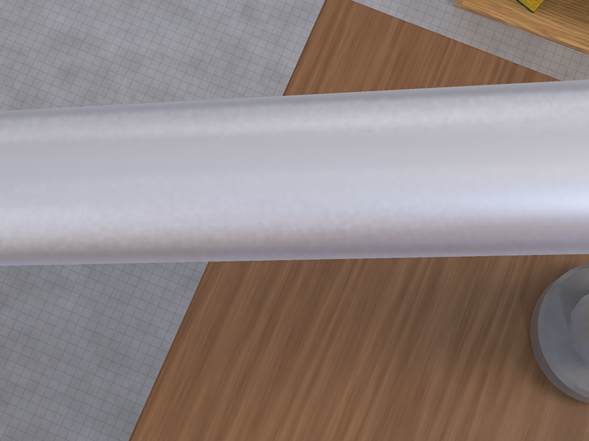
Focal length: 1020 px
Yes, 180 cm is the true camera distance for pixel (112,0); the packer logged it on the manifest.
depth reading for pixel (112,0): 180 cm.
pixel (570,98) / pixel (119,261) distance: 18.2 cm.
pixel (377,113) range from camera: 36.9 cm.
